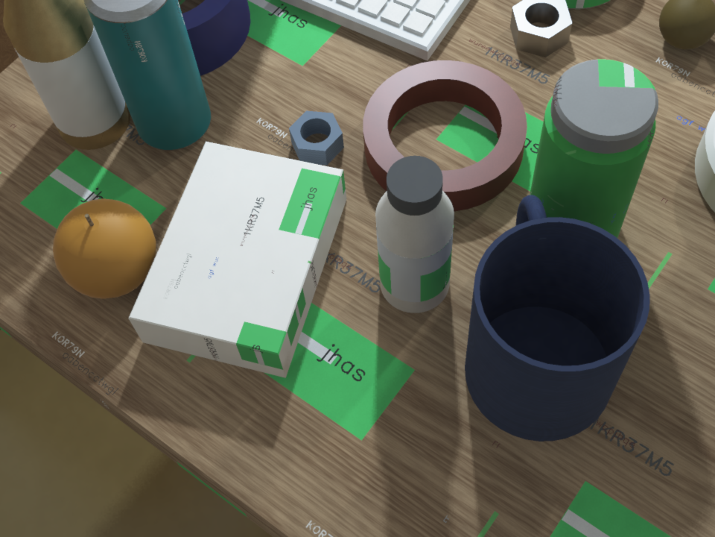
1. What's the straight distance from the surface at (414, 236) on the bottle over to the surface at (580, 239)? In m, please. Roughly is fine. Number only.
0.09
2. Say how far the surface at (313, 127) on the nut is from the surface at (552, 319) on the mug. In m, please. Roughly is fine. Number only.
0.21
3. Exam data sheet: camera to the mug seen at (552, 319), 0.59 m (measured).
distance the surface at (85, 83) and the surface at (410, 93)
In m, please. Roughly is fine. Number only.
0.22
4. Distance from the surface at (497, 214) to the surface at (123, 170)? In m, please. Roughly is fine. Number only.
0.26
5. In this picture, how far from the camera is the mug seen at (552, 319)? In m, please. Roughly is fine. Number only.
0.59
